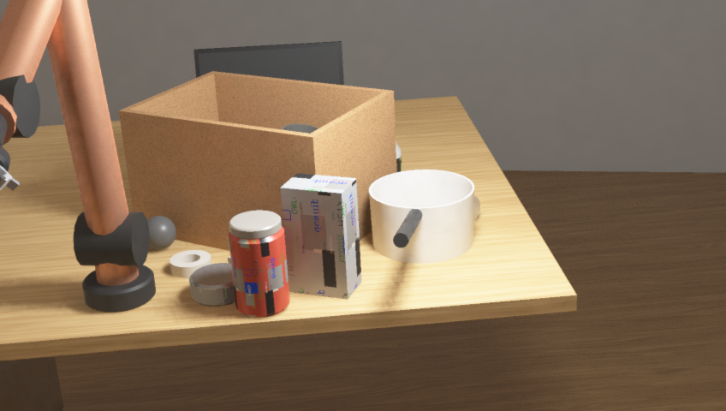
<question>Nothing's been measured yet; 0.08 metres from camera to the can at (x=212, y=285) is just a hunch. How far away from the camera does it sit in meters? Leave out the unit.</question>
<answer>1.57</answer>
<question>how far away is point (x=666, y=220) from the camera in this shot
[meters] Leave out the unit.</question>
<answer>3.66</answer>
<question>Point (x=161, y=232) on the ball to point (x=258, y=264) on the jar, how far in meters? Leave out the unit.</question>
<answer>0.31</answer>
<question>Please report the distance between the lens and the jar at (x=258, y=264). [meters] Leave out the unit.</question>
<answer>1.51</answer>
